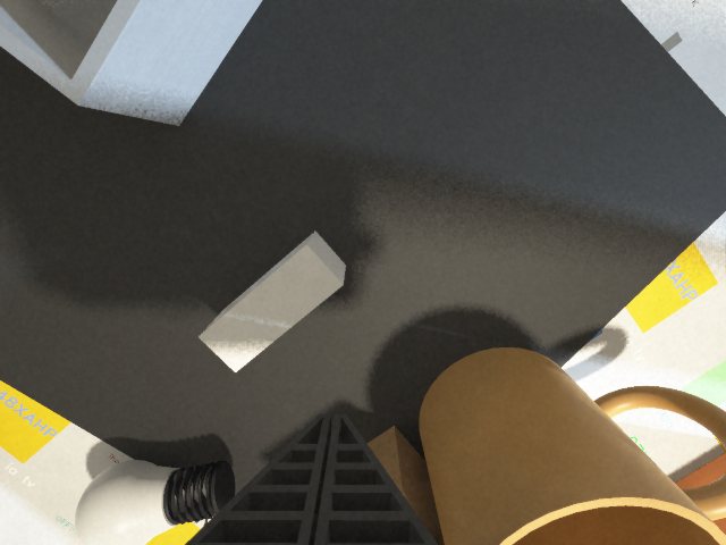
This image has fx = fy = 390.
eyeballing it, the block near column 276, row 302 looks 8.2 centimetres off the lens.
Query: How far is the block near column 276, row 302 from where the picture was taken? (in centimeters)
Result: 16.1 centimetres.
